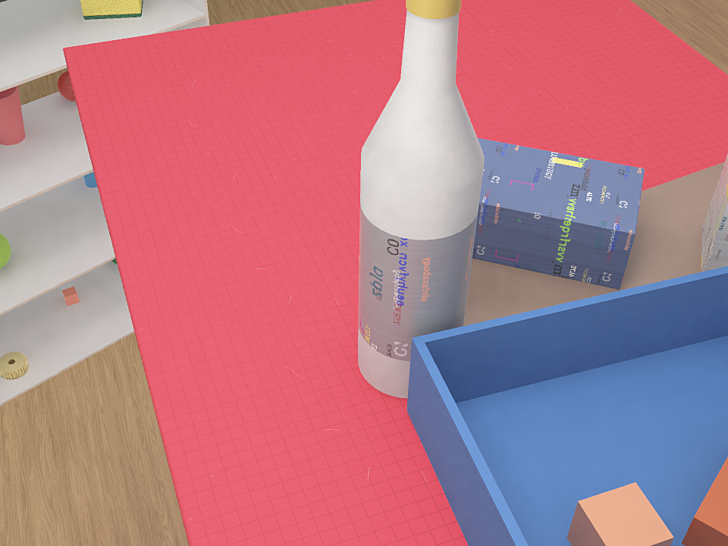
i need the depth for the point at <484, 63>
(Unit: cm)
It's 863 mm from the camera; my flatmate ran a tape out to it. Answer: The camera is 86.3 cm from the point at <484, 63>.
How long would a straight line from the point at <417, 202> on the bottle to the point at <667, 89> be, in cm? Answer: It comes to 47.8 cm.
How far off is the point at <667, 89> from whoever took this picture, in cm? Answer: The camera is 83.3 cm from the point at <667, 89>.
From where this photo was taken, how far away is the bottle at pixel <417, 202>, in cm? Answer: It's 45.1 cm away.
